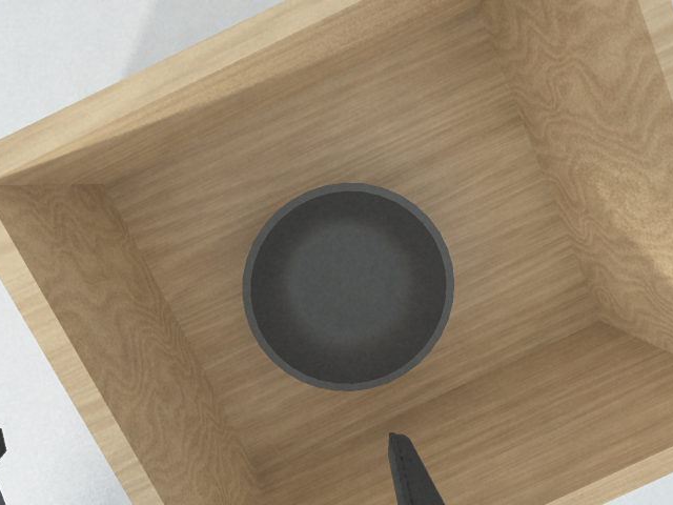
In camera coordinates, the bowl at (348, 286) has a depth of 20.2 cm.
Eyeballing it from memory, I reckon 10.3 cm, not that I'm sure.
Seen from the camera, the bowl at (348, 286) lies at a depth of 20.2 cm.
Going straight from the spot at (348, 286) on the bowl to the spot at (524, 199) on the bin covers 8.1 cm.
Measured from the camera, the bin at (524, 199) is 20.7 cm away.
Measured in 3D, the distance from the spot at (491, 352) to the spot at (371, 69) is 12.8 cm.
